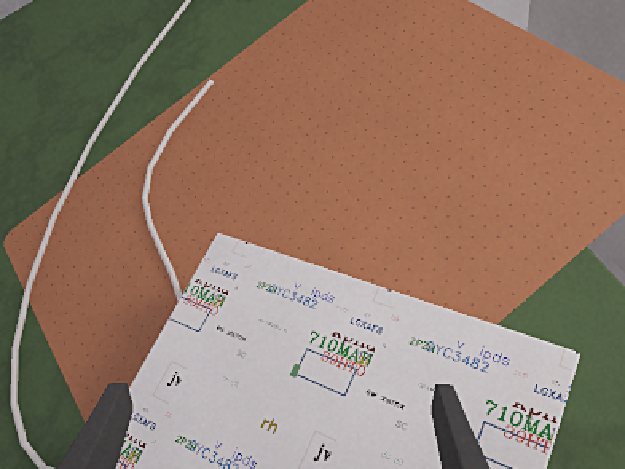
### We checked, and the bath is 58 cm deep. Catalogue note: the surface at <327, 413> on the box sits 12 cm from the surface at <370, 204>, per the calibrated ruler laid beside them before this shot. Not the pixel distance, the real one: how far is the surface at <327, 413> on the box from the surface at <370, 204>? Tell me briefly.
Straight line: 12 cm.

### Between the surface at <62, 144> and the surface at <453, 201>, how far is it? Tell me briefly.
I get 26.5 cm.

